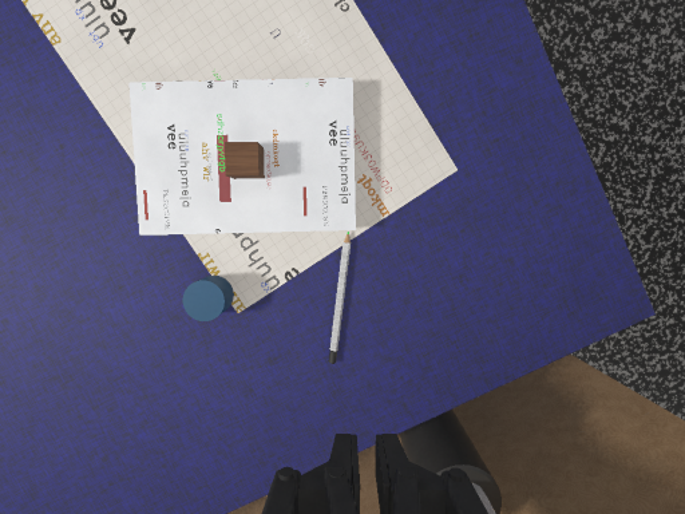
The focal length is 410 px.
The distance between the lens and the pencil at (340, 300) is 44 cm.
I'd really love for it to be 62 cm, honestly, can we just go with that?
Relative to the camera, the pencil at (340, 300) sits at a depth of 44 cm.
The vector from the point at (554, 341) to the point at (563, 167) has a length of 19 cm.
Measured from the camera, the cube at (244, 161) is 38 cm away.
